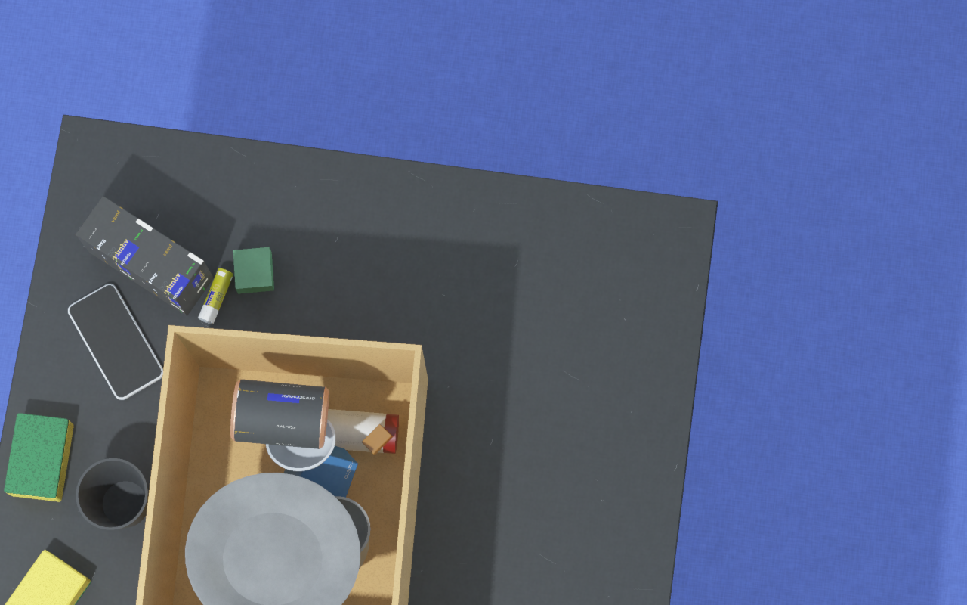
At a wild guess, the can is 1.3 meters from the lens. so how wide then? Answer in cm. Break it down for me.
Distance from the camera ≈ 248.7 cm
Opposite edges: (276, 445), (282, 382)
Span in the image = √((282 - 276)² + (445 - 382)²) = 63 px
Focal length ≈ 2110 px
Actual span = distance from the camera × span in the image / focal length = 248.7 × 63 / 2110 = 7.4 cm
